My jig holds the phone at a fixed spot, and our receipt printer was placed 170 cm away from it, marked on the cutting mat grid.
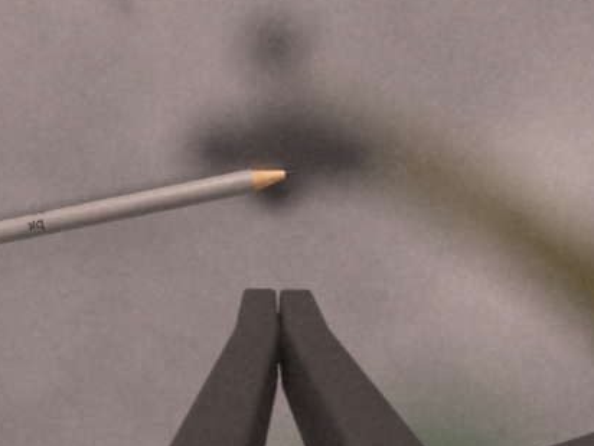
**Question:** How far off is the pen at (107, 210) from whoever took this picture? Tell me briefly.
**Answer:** 19 cm or so.

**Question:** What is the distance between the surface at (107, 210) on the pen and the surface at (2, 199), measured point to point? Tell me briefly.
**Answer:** Roughly 4.6 cm.

